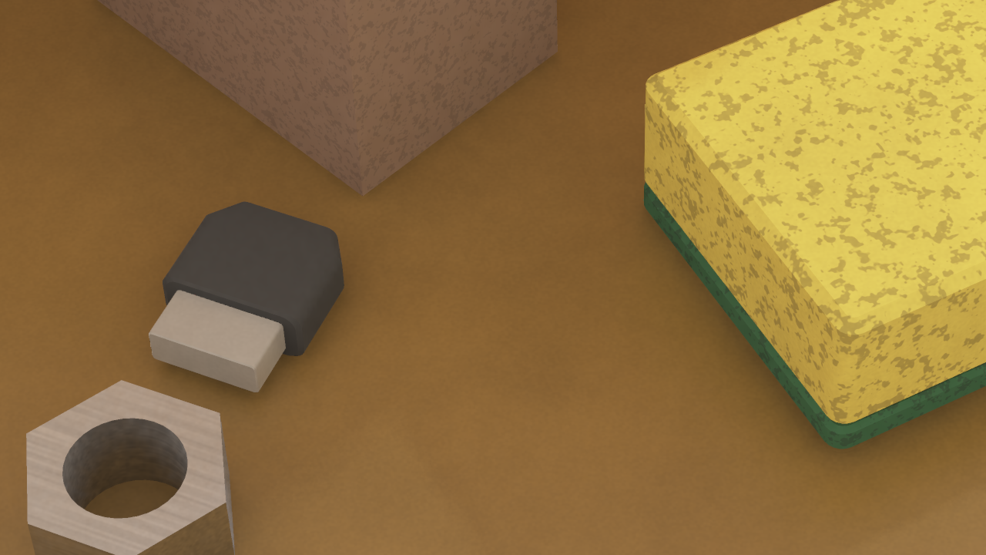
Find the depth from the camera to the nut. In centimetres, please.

50 cm

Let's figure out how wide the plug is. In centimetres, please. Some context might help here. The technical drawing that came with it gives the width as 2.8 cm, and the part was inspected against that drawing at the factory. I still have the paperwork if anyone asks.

2.8 cm

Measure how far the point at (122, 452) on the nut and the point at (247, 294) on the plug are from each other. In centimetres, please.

3.7 cm

